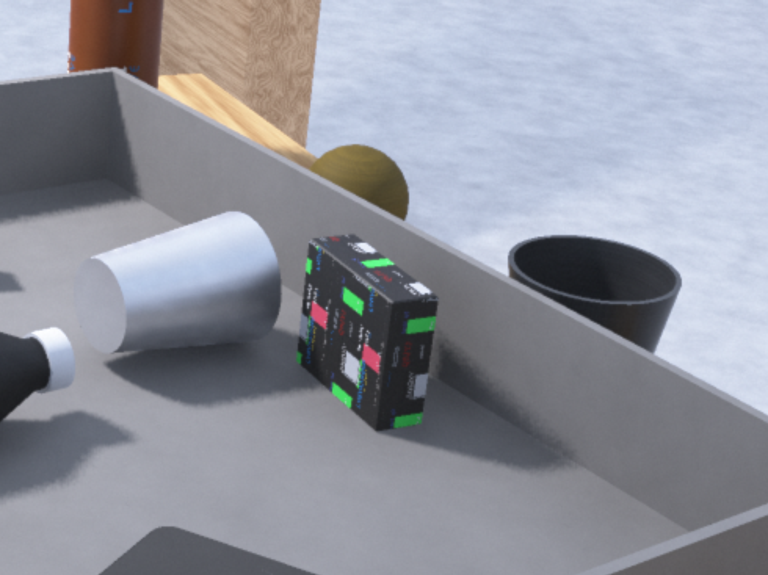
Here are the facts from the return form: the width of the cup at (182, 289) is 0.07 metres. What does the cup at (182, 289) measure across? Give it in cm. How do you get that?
Real span ≈ 7.0 cm (your figure)
There's nothing to calculate: the width is 7.0 cm.
